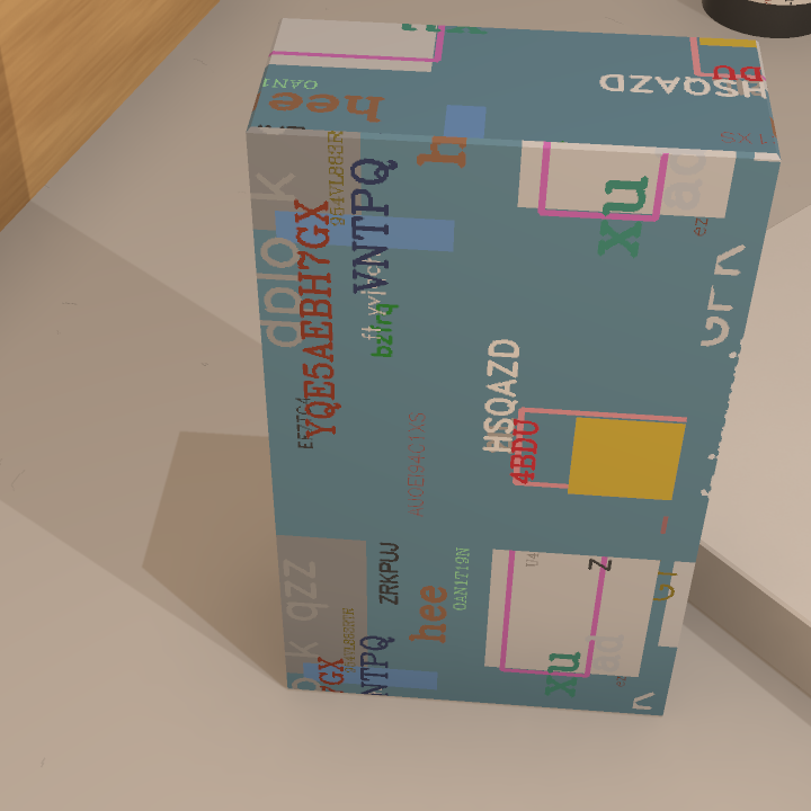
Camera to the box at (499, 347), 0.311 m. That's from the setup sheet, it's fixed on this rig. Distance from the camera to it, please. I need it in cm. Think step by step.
Depth ≈ 31.1 cm (given)
Answer: 31.1 cm
